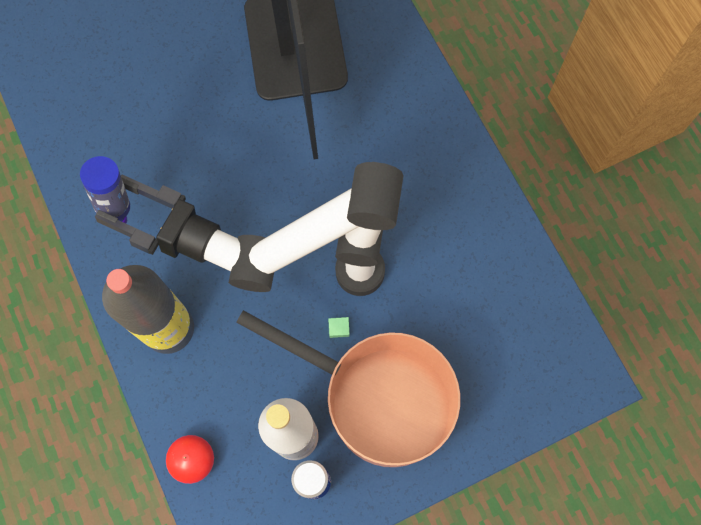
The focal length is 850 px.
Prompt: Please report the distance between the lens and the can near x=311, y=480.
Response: 48.6 in

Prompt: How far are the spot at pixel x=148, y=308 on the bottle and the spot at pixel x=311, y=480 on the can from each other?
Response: 13.4 in

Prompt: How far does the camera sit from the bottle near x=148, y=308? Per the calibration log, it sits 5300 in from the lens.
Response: About 47.1 in, going by the photo. Is 5300 in a typo?

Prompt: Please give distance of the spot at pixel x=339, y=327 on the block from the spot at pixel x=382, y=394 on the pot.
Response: 5.2 in

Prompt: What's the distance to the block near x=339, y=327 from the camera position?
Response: 55.8 in

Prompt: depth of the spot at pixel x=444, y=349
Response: 56 in

